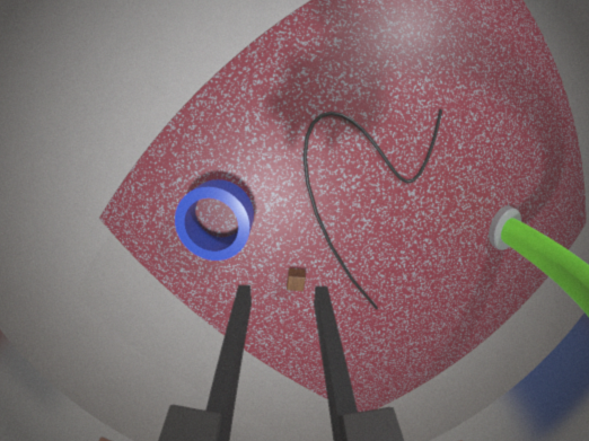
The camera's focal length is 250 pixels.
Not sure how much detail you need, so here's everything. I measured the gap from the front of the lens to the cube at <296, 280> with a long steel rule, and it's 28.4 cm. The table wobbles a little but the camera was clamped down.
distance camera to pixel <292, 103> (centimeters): 23.6
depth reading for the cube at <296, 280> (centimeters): 28.4
